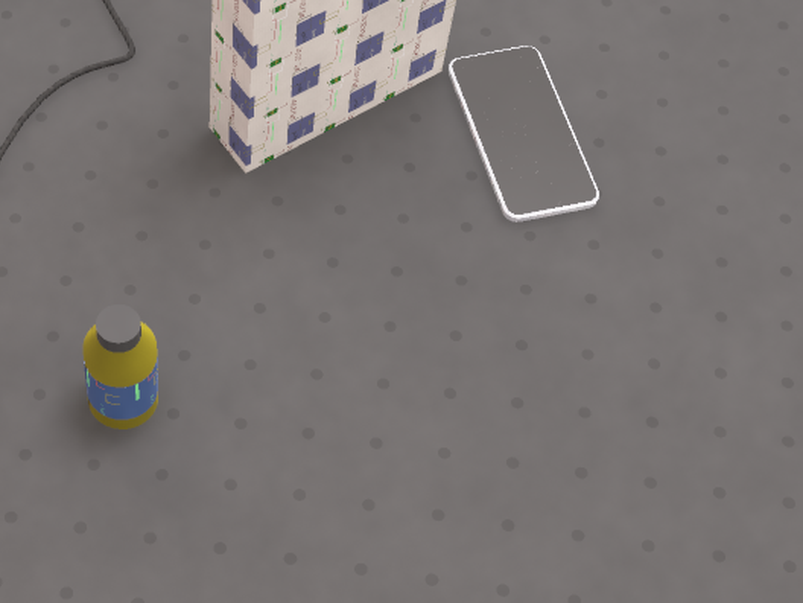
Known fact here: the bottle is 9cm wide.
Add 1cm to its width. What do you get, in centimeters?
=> 10cm
